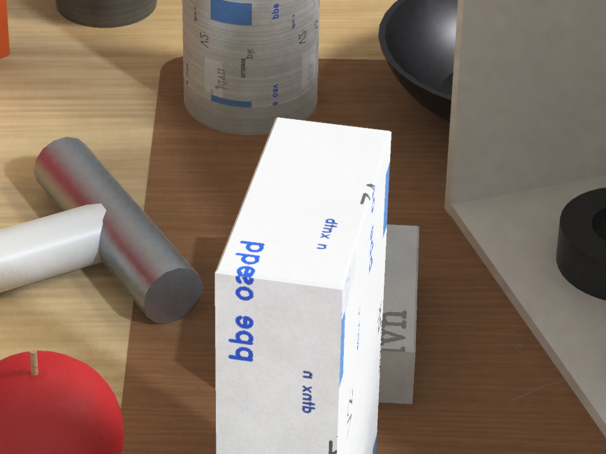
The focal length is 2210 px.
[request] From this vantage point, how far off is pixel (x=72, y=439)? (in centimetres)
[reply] 77.7 cm
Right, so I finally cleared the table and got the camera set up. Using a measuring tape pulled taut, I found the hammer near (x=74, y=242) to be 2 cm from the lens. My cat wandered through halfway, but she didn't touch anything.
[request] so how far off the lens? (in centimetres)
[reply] Roughly 91.6 cm. The 2 cm figure must have the wrong number or unit.
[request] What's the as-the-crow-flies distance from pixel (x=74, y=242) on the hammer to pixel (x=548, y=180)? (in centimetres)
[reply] 21.5 cm
